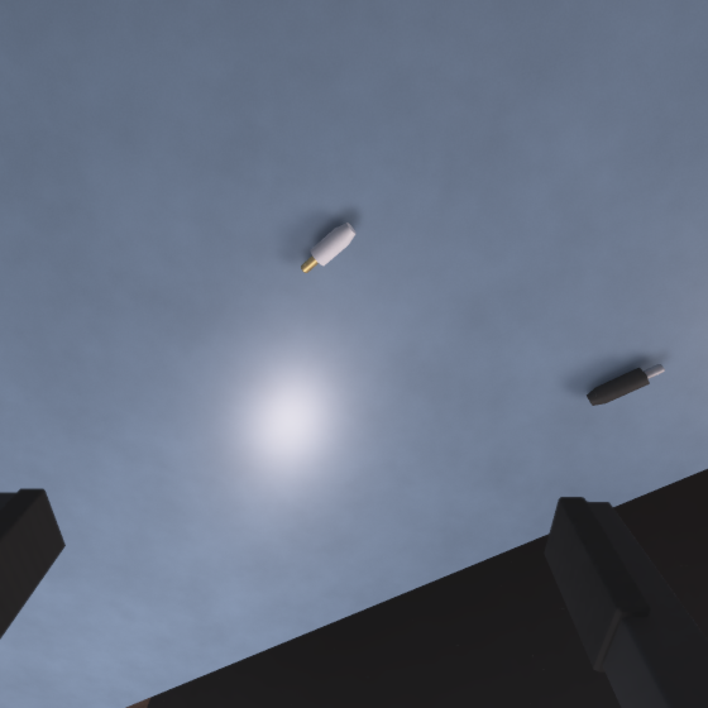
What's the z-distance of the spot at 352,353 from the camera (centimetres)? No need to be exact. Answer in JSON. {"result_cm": 29}
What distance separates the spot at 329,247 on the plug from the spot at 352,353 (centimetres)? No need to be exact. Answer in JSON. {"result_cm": 7}
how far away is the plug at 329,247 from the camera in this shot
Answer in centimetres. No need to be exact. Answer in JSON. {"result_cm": 25}
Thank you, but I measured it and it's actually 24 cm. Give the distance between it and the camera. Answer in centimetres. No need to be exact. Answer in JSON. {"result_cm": 24}
